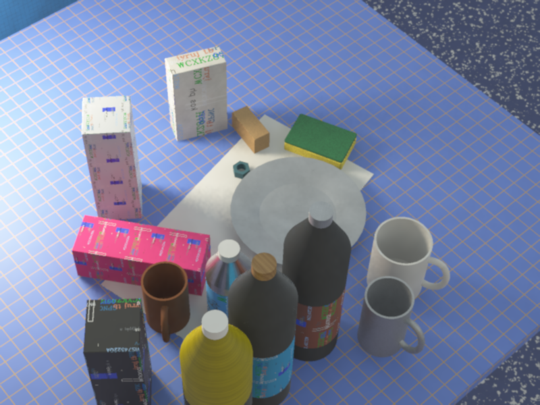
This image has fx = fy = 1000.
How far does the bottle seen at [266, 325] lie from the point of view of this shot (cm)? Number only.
122
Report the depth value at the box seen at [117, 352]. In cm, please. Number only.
124
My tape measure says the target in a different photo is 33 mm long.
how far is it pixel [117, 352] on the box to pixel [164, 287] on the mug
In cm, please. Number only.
26
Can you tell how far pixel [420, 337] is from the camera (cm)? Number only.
139
